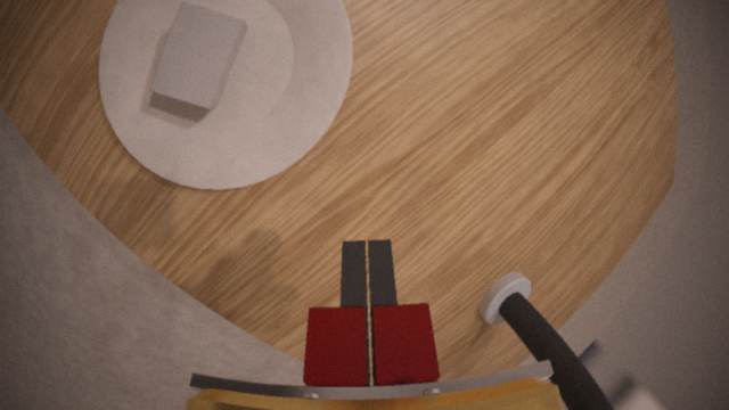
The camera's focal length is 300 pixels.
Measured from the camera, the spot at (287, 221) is 26 centimeters away.
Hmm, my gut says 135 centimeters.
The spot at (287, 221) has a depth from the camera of 26 centimeters.
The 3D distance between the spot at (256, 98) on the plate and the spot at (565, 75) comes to 34 centimeters.
